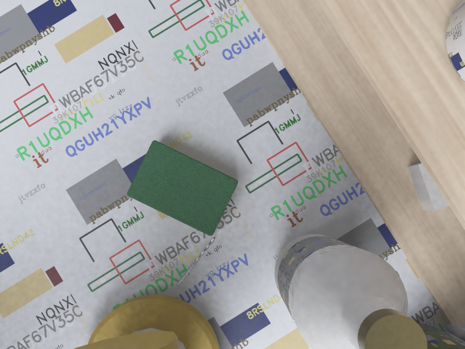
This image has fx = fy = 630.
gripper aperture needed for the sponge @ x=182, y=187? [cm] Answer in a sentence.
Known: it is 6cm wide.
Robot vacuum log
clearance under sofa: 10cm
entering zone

No need to estimate: it's 6cm.

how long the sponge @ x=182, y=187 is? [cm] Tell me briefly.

9cm end to end.

